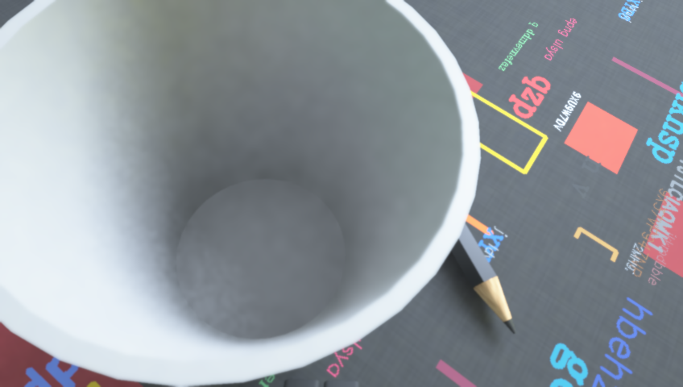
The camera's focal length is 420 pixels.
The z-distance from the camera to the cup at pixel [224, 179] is 0.152m.
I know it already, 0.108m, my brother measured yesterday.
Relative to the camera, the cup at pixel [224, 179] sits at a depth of 0.108m.
